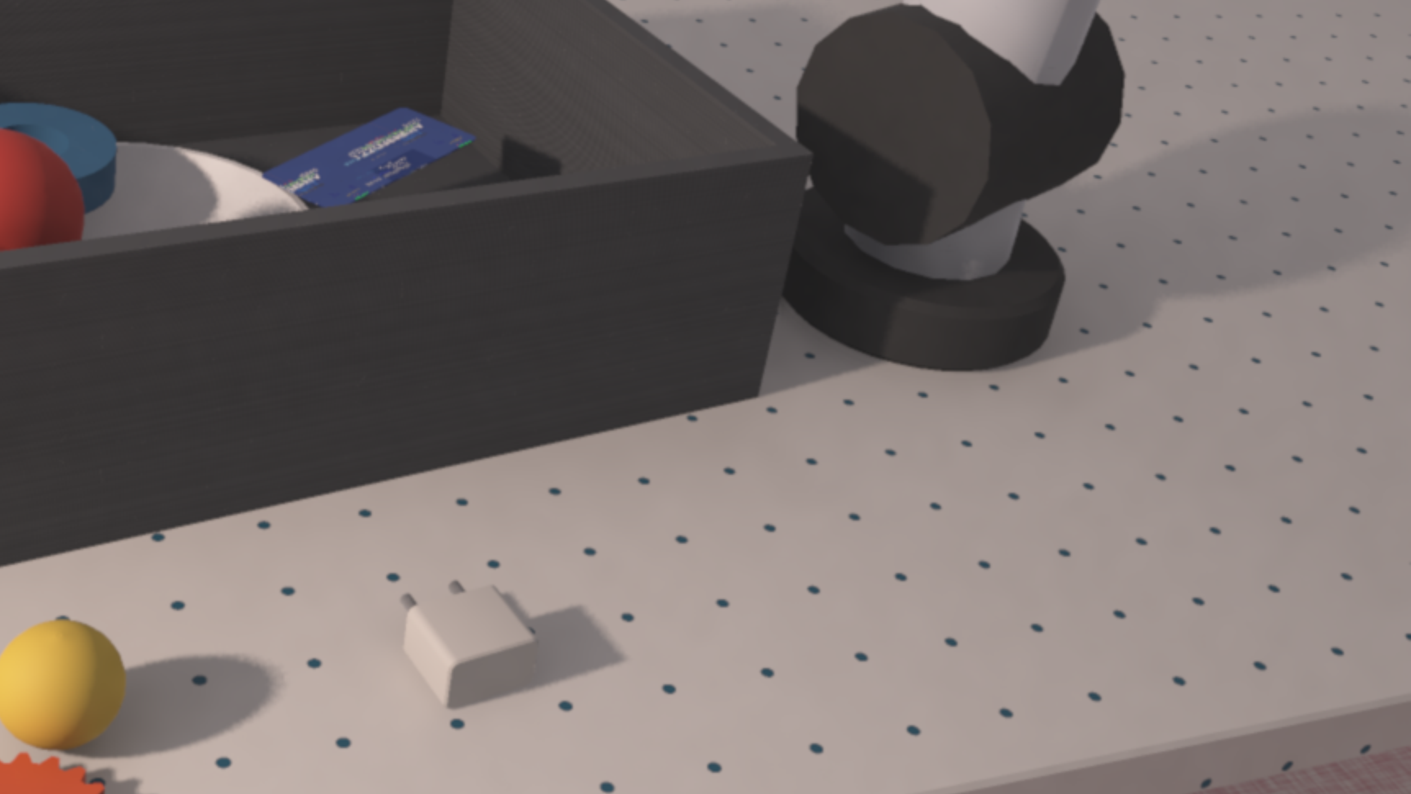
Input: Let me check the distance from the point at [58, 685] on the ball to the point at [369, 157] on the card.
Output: The distance is about 34.9 centimeters.
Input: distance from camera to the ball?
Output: Roughly 55.2 centimeters.
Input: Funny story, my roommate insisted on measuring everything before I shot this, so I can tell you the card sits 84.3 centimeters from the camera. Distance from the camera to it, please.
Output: The answer is 84.3 centimeters.
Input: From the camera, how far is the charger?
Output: That's 61.3 centimeters.
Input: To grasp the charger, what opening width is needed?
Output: 4 centimeters wide.
